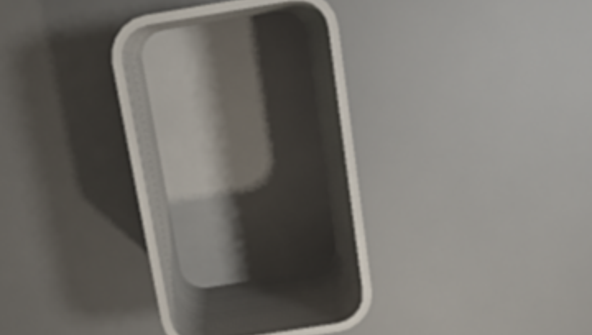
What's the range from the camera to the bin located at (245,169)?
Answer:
37.1 cm.
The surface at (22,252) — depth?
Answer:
36.8 cm.
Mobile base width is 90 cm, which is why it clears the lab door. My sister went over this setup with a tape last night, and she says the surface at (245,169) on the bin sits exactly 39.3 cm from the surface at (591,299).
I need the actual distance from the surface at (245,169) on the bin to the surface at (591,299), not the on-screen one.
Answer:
39.3 cm.
